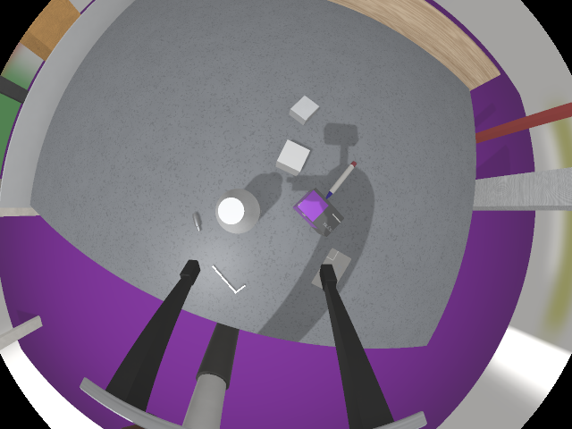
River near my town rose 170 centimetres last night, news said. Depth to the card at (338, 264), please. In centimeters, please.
39.8
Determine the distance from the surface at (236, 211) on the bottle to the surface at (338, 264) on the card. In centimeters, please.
27
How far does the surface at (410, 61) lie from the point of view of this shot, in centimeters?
42.2
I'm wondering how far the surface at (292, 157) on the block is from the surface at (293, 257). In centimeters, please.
19.3
